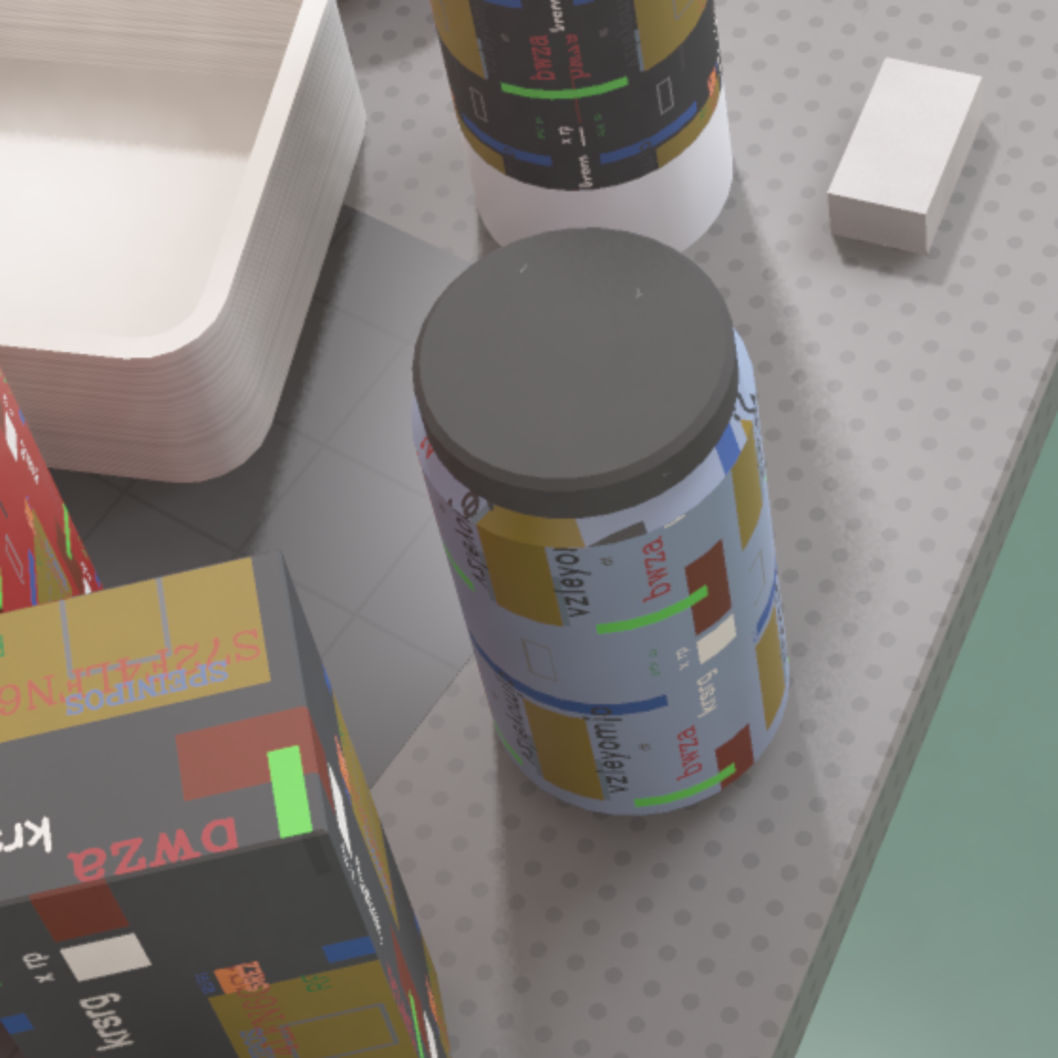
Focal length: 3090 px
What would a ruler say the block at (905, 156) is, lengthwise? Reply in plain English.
About 0.055 meters, I think.
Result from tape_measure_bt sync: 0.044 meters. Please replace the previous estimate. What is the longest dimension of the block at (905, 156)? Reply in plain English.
0.044 meters.
